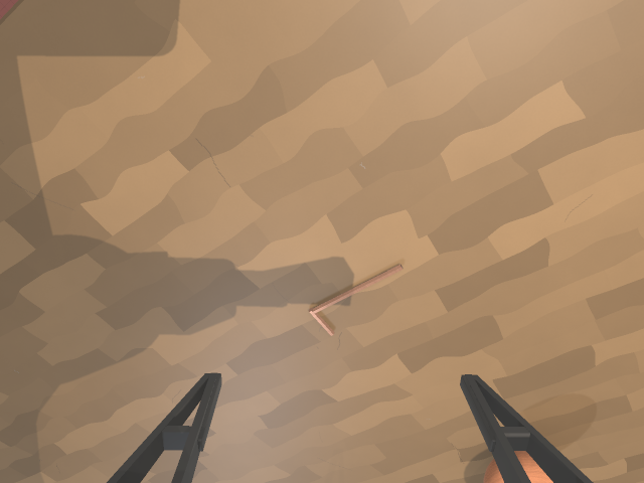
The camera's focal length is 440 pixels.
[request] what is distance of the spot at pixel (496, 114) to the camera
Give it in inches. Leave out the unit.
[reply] 8.2
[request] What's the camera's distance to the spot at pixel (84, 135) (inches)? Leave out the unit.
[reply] 8.8
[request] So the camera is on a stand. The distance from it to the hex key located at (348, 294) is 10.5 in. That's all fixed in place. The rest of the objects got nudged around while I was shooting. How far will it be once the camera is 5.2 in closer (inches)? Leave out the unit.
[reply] 5.3
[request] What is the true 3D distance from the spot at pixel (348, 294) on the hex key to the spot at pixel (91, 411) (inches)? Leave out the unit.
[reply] 9.1
